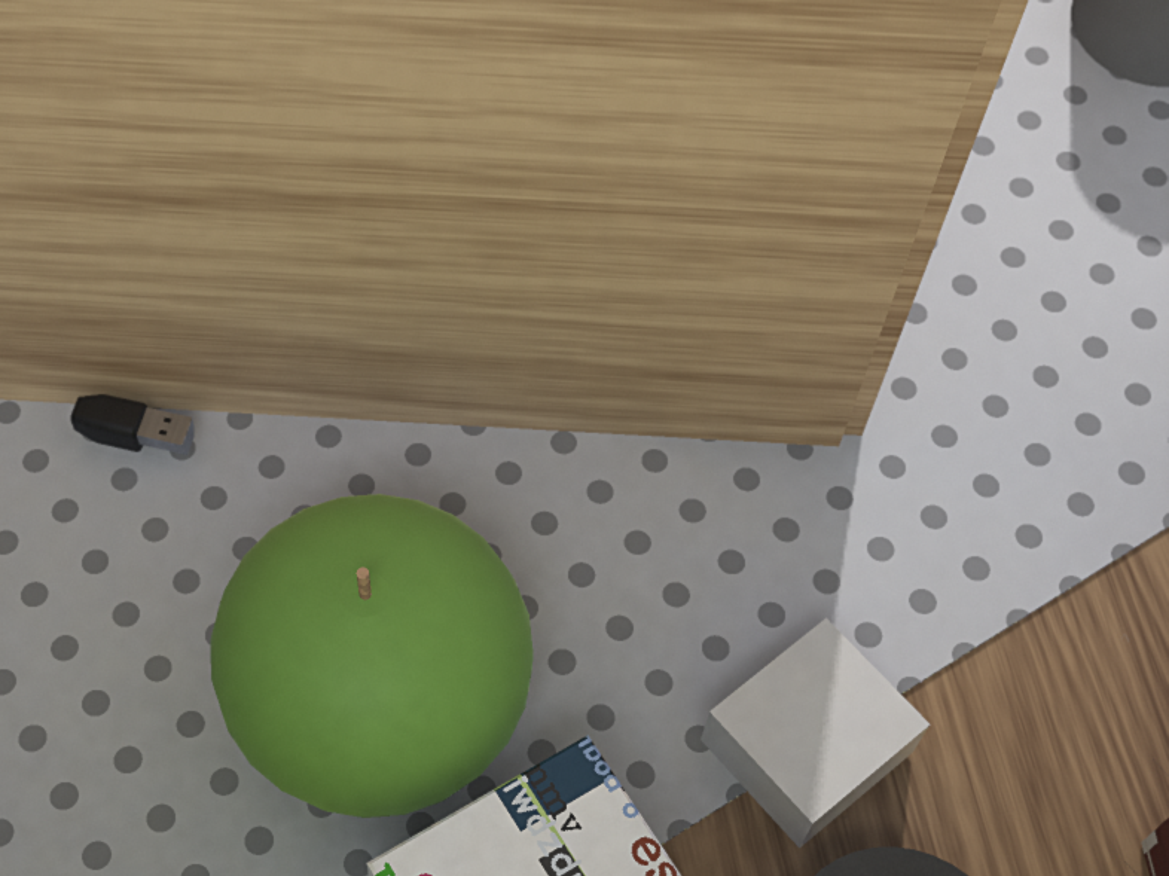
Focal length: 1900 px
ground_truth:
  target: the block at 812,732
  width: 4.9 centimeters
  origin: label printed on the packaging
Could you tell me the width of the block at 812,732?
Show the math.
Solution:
Real size = 4.9 cm (from the question)
Answer: 4.9 cm
